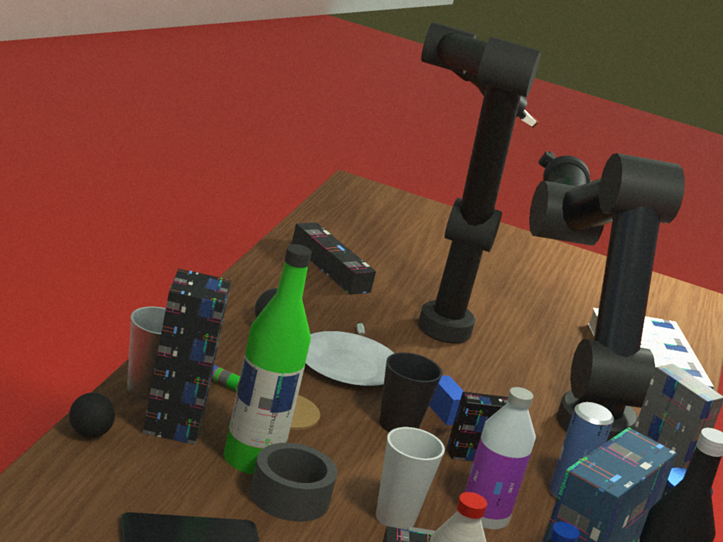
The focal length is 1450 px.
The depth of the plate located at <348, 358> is 2.17 metres.
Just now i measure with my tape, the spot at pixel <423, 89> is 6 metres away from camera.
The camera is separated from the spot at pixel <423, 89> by 6 metres.
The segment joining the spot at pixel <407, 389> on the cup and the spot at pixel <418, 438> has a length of 0.16 metres.
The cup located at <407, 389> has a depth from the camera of 1.98 metres.
